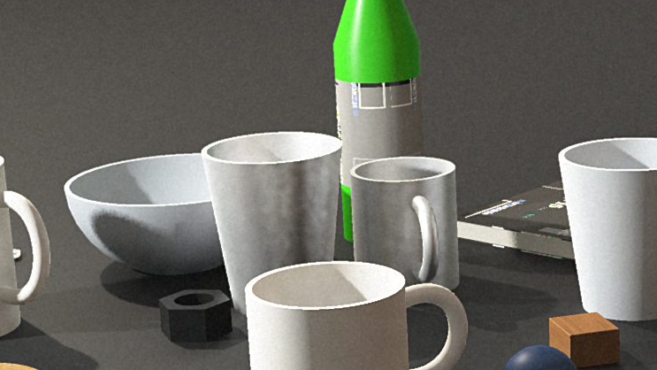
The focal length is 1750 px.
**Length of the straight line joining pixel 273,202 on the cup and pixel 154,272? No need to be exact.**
approximately 16 centimetres

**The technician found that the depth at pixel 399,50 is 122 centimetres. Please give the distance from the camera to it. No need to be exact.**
122 centimetres

